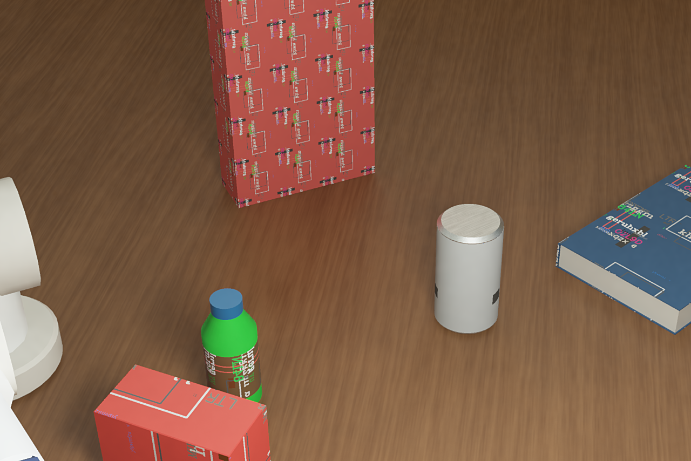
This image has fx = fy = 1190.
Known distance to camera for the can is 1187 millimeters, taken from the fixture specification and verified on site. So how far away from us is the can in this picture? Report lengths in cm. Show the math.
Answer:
Distance from the camera ≈ 118.7 cm (your figure)
There's nothing to calculate: the depth is 118.7 cm.
